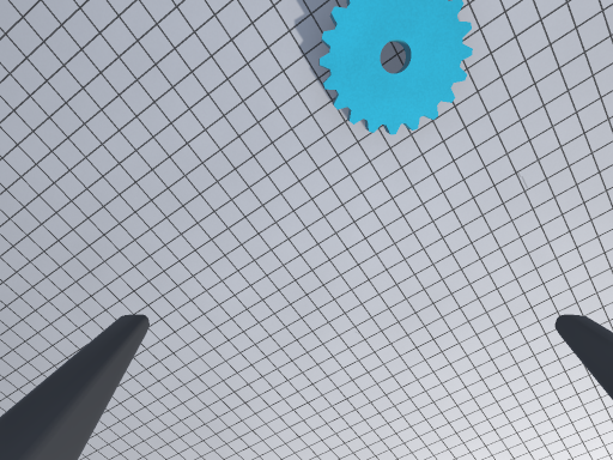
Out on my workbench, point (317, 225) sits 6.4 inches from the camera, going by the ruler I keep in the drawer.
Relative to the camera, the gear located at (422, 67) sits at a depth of 5.1 inches.
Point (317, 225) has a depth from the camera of 6.4 inches.
